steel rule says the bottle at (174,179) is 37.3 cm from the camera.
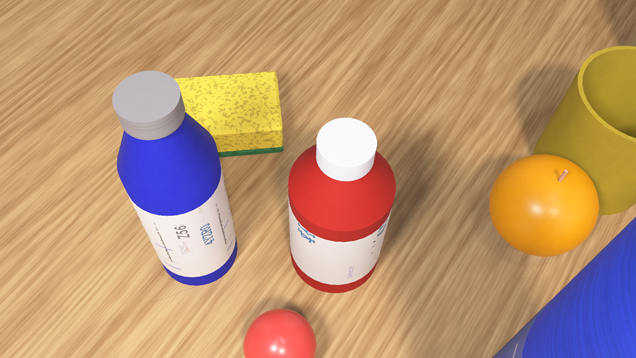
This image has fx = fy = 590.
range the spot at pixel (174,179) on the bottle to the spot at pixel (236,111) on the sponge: 19.2 cm
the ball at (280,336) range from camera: 42.8 cm
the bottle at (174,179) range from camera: 37.3 cm
